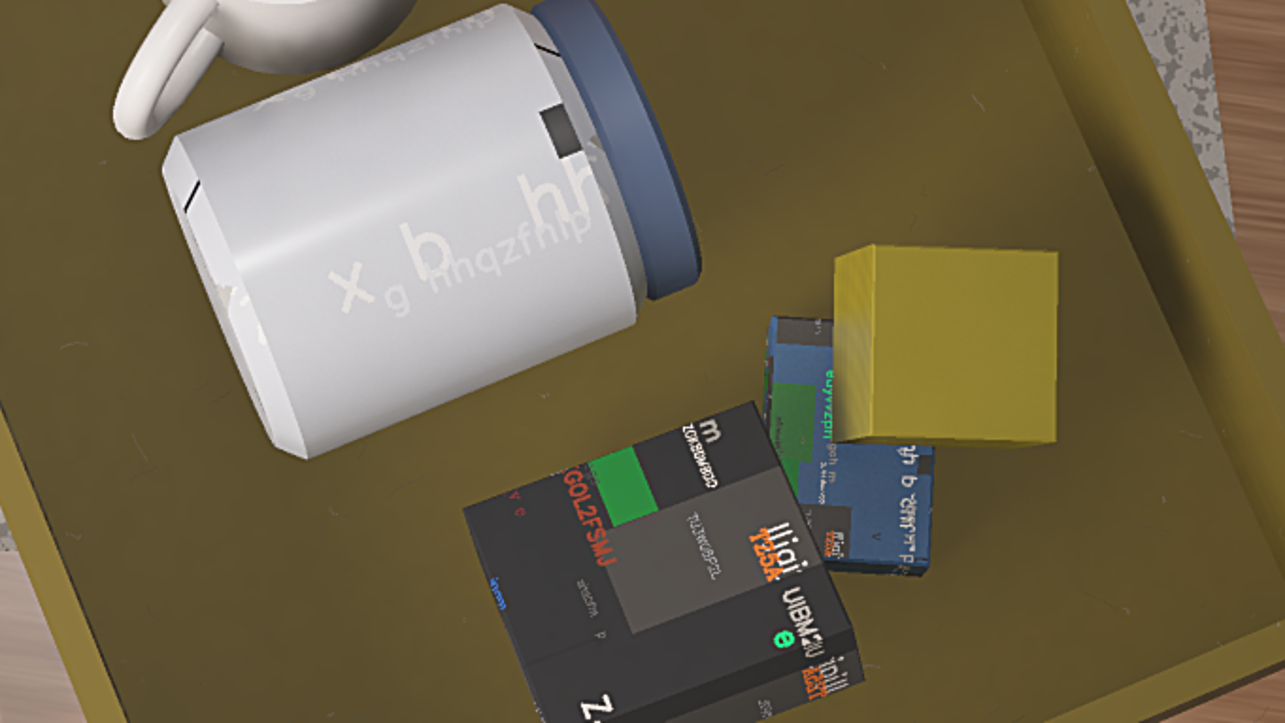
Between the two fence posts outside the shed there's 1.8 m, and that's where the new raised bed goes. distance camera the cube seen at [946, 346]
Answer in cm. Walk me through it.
Real size ≈ 5.6 cm
Edges: (835, 344), (1057, 348)
Size in pixels = √((1057 − 835)² + (348 − 344)²) = 222 px
Focal length ≈ 5080 px
Distance from the camera = focal length × real size ÷ size in pixels = 5080 × 5.6 ÷ 222 = 128.1 cm
